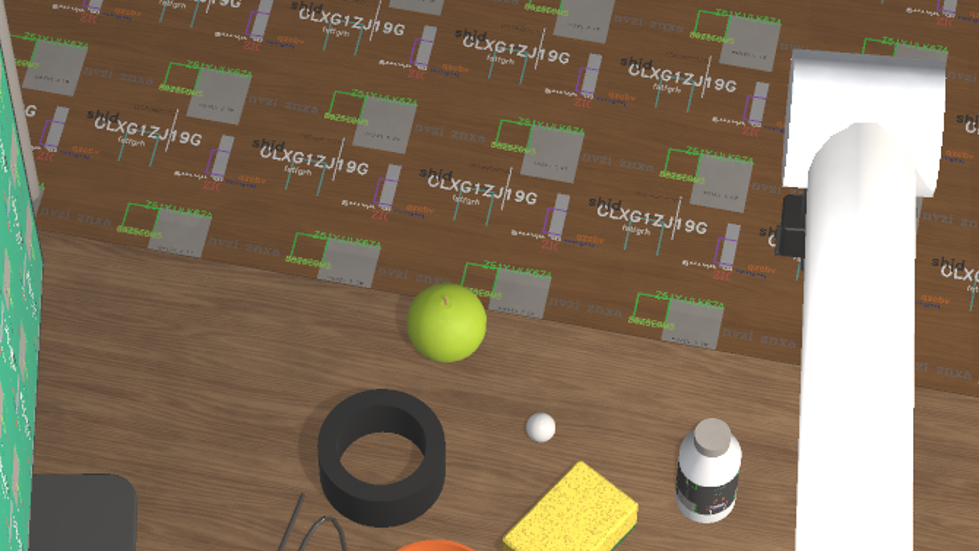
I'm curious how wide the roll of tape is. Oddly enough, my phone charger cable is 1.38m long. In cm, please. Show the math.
Distance ~ 307.2 cm
Opposite edges: (319, 458), (444, 458)
Size in pixels = 444 - 319 = 125 px
Focal length ~ 3660 px
True size = distance * size in pixels / focal length = 307.2 * 125 / 3660 = 10.5 cm
